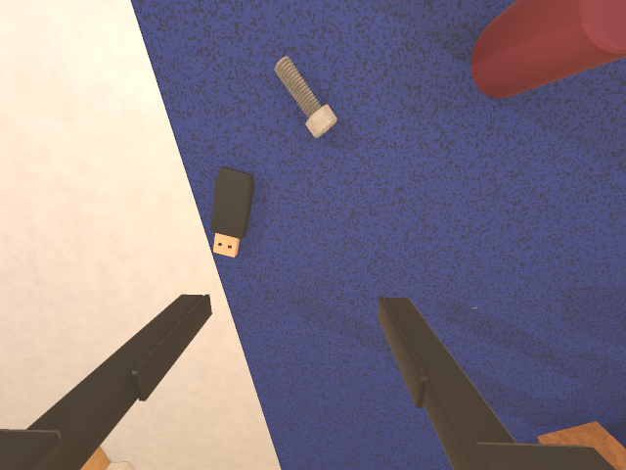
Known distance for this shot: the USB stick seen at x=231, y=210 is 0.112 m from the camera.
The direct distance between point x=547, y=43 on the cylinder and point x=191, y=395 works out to 1.495 m.
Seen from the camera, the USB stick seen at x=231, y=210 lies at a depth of 0.112 m.
